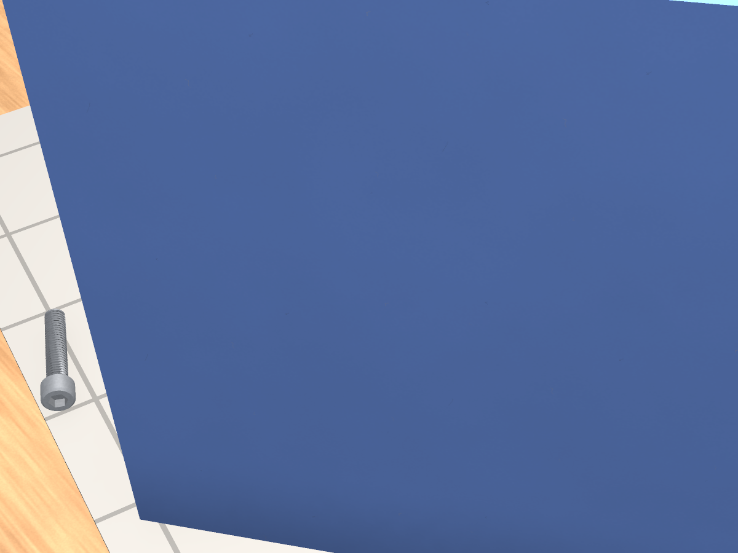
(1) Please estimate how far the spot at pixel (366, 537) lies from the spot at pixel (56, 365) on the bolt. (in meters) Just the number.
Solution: 0.14
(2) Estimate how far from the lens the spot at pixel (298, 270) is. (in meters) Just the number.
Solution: 0.386
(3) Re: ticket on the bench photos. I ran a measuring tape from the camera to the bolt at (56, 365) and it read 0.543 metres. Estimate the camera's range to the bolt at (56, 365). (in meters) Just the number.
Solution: 0.543
